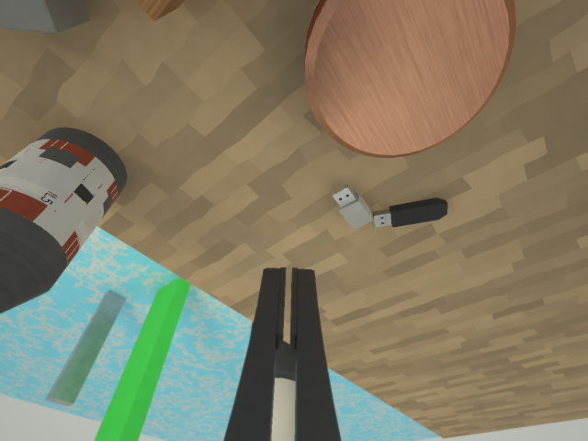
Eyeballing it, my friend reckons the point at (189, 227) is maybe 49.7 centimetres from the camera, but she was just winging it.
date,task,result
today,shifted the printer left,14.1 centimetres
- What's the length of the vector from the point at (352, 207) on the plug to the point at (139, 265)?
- 175.9 centimetres
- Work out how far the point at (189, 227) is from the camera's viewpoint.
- 24.4 centimetres
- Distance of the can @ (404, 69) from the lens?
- 12.9 centimetres
